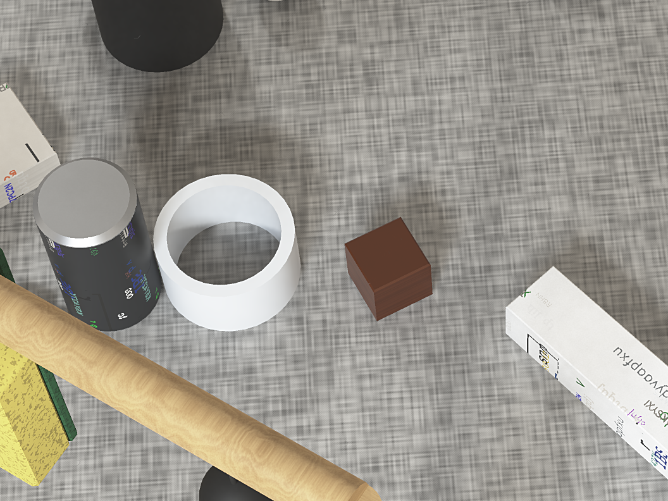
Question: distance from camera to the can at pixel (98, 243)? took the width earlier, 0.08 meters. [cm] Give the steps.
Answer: Physical size = 8.0 cm (from the question)
Opposite edges: (49, 259), (147, 230)
Size in the image = sqrt((147 - 49)^2 + (259 - 230)^2) = 102 px
Focal length ≈ 2200 px
Distance from the camera = focal length * physical size / size in the image = 2200 * 8.0 / 102 = 172.5 cm
